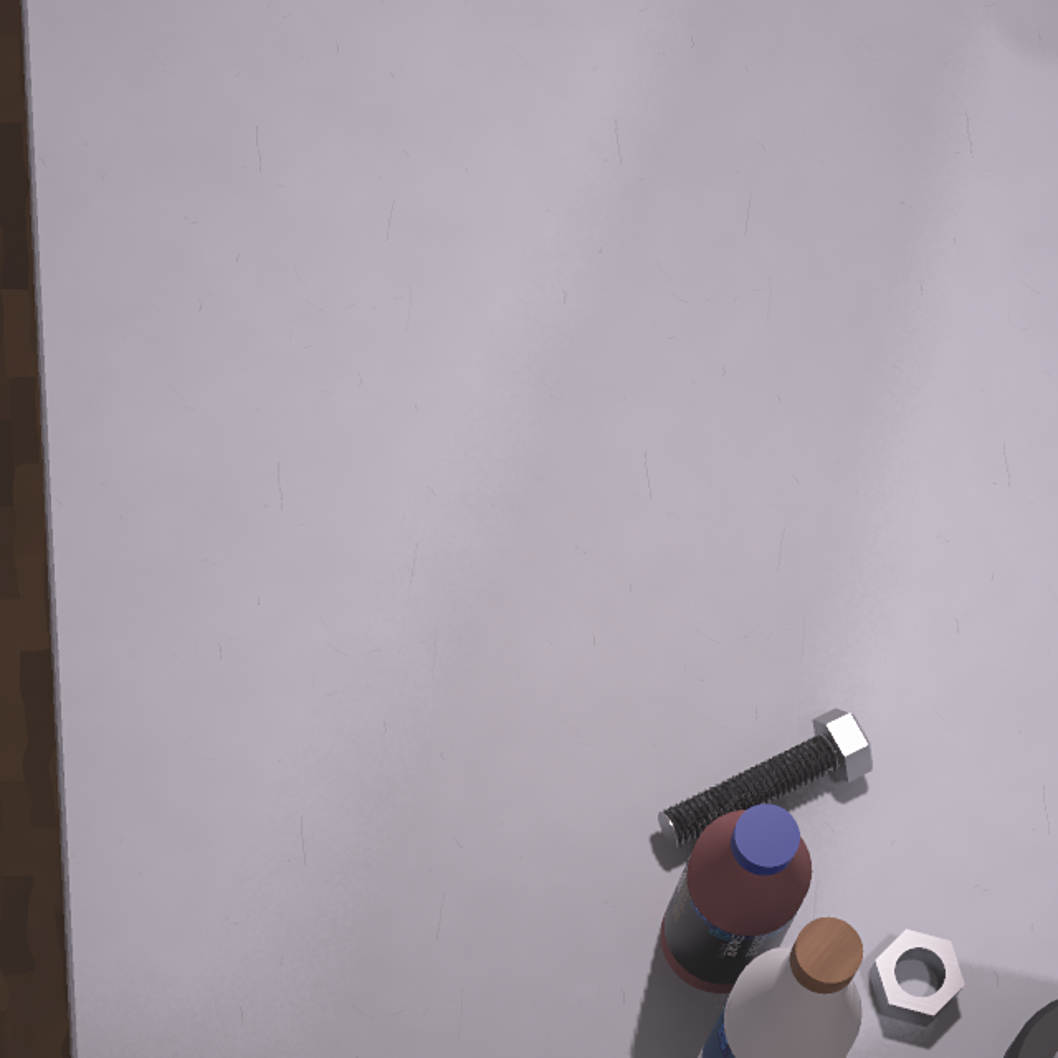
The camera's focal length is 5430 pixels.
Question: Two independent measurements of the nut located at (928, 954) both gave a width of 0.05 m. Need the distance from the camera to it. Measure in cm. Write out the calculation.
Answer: True span ≈ 5.0 cm (from the question)
Endpoints: (881, 1013), (951, 943)
Apparent span = √((951 - 881)² + (1013 - 943)²) = 99 px
Distance = focal length · true span / apparent span = 5430 · 5.0 / 99 = 274.2 cm
